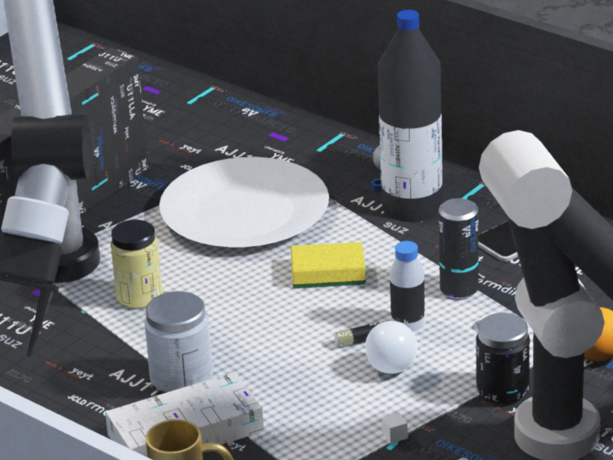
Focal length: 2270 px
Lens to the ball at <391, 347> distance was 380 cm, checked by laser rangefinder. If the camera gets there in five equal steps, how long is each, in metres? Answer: It works out to 0.76 metres.
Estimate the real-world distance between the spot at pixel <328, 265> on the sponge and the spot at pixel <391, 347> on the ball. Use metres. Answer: The straight-line distance between the spot at pixel <328, 265> on the sponge and the spot at pixel <391, 347> on the ball is 0.32 metres.
